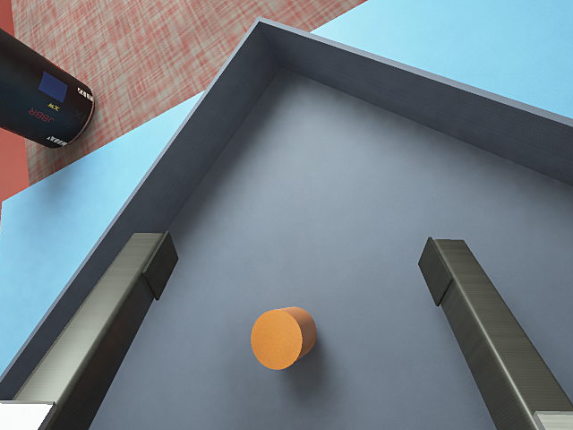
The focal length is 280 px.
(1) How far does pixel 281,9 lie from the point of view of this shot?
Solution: approx. 211 mm
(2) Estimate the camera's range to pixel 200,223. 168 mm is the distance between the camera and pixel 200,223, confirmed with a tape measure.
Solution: 168 mm
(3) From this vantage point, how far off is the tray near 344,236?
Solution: approx. 136 mm
